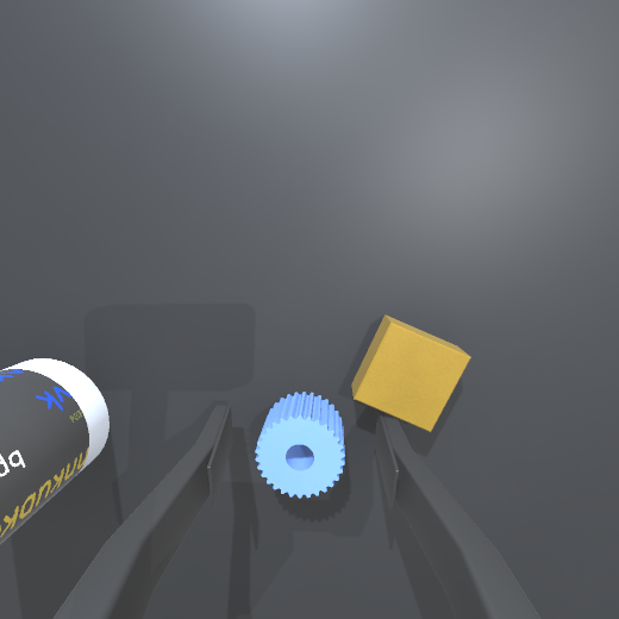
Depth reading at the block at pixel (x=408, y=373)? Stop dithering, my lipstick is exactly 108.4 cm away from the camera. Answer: 14.5 cm
